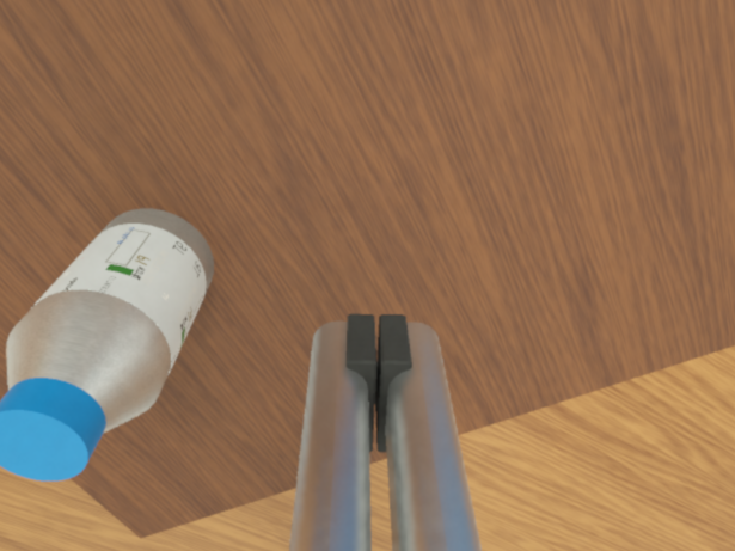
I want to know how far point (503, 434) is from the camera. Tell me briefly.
0.31m, roughly.
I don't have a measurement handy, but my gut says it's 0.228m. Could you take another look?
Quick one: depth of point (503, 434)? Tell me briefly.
0.31m or so.
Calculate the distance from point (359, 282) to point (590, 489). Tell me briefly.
Estimated: 0.208m.
